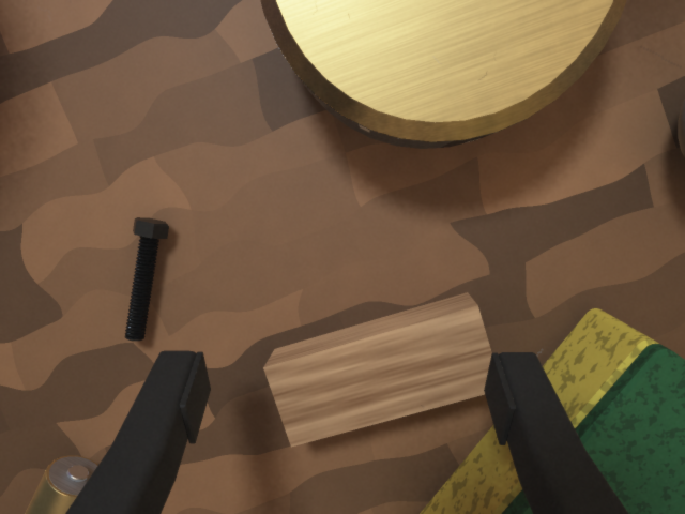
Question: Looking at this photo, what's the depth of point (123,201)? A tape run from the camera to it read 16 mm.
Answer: That 16 mm doesn't fit this picture. I'd estimate 16 centimeters.

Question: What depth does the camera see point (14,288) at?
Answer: ~16.6 centimeters.

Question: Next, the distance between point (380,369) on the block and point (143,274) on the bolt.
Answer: ~7.6 centimeters.

